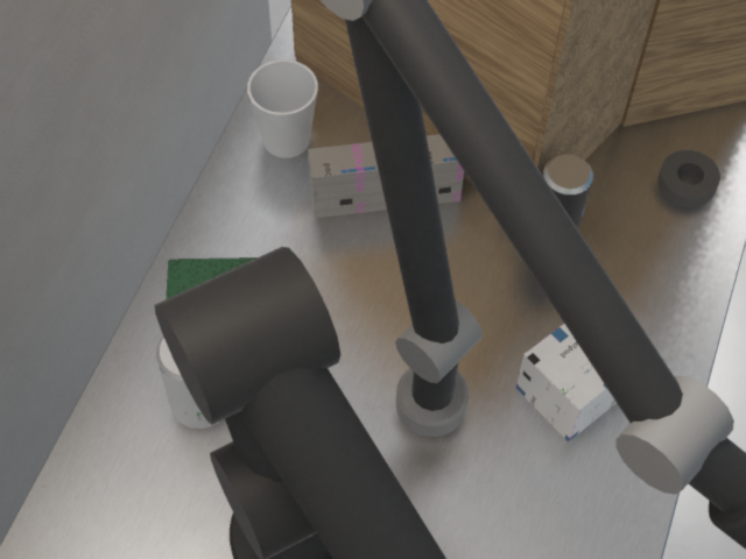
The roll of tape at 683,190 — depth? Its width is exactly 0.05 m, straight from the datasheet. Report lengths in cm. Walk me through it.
Physical span ≈ 5.0 cm (from the question)
Edges: (661, 169), (717, 188)
Apparent span = √((717 - 661)² + (188 - 169)²) = 59 px
Focal length ≈ 1290 px
Distance from the camera = focal length × physical span / apparent span = 1290 × 5.0 / 59 = 109.3 cm
